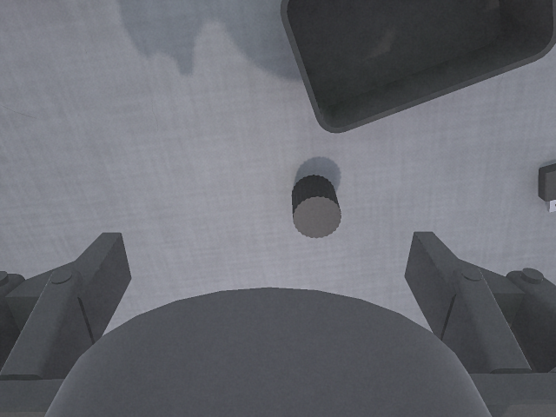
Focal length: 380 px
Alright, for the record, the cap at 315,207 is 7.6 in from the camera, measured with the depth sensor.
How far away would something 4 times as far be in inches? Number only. 30.4
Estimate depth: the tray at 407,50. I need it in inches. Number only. 7
